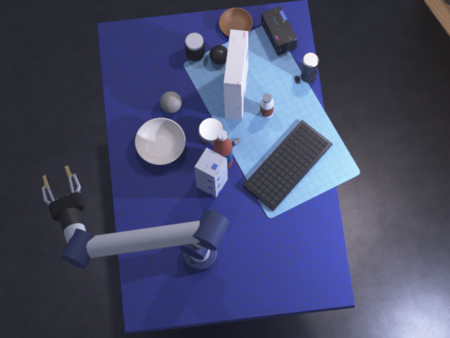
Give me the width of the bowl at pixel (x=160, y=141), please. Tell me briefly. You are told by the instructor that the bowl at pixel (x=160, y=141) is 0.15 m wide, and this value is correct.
0.15 m, going by the figure you gave.

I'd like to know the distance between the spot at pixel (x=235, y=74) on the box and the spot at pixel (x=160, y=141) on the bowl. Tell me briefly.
I get 0.38 m.

